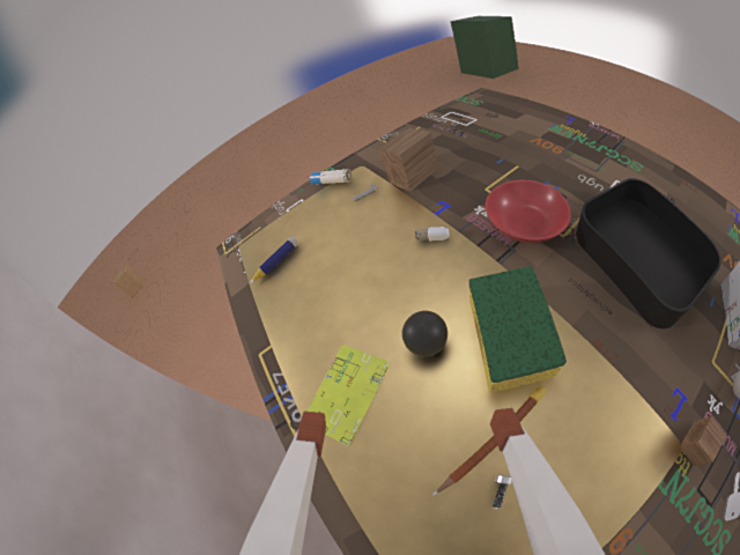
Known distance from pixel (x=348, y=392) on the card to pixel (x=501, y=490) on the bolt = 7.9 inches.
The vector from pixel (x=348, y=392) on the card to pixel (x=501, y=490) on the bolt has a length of 7.9 inches.
